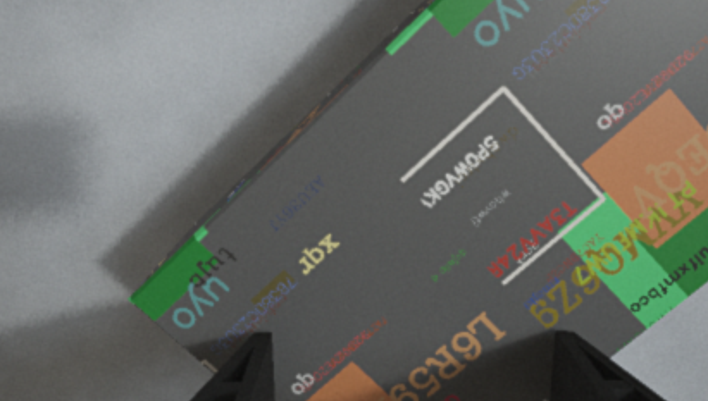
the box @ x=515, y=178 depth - 9.9 cm
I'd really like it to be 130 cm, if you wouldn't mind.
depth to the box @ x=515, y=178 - 9.9 cm
